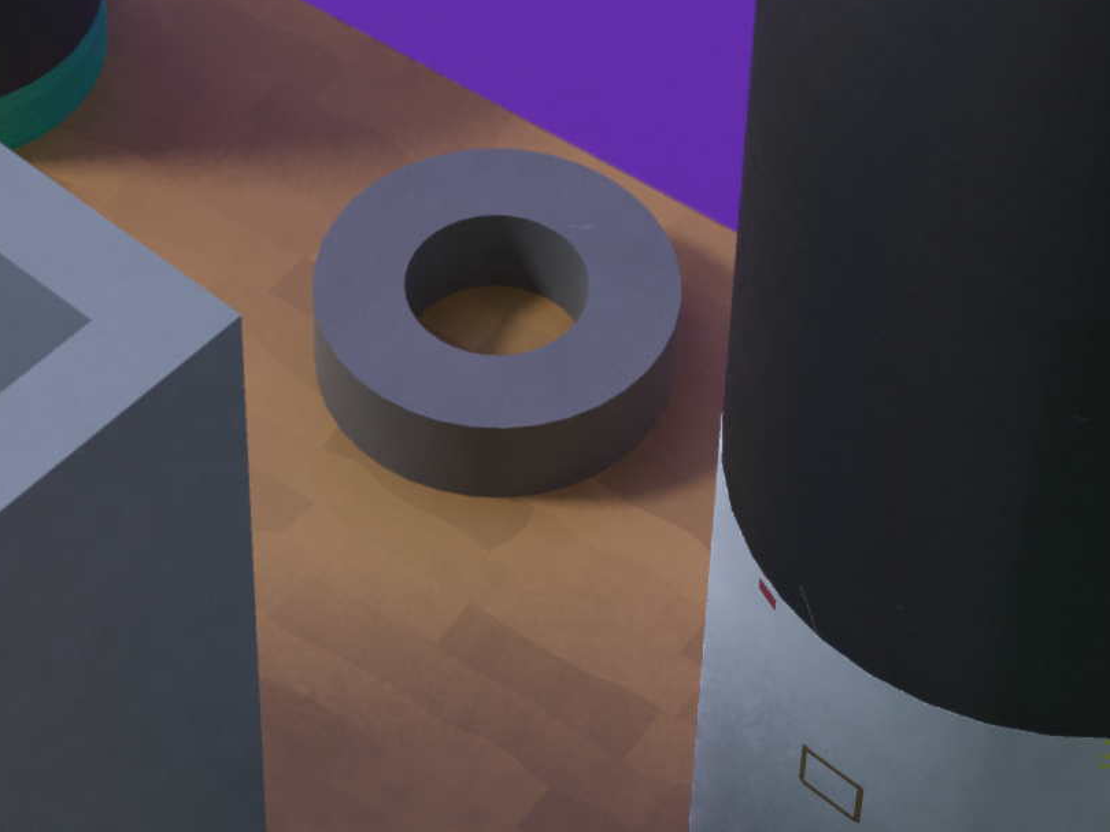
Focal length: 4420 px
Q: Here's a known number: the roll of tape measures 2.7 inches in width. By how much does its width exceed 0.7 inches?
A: That would be 2 inches.
